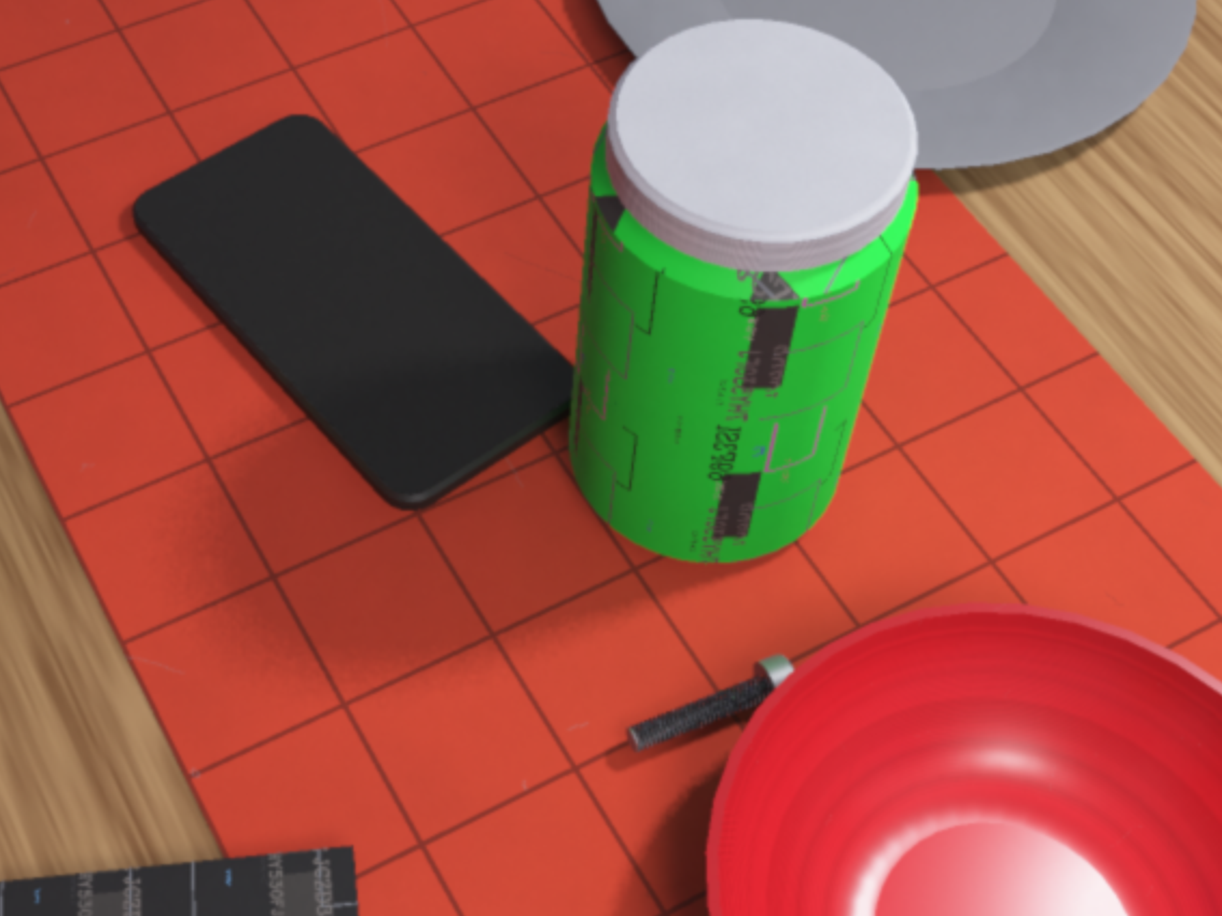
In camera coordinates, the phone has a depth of 63.1 cm.
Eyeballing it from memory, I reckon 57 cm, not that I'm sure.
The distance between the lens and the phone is 63.1 cm.
